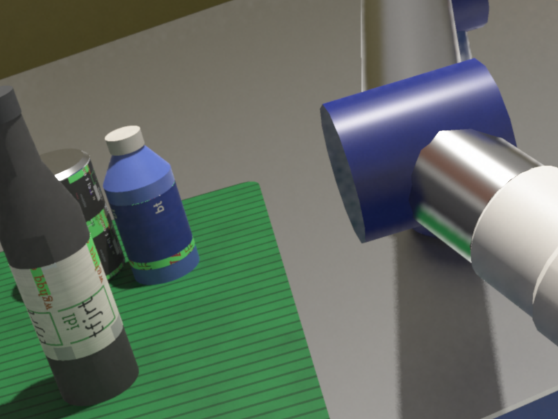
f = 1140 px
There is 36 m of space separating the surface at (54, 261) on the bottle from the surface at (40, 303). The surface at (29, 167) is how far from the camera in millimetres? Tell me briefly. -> Depth: 758 mm.
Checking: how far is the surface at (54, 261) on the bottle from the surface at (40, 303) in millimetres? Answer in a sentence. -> 36 m can't be right. It looks like about 36 mm.
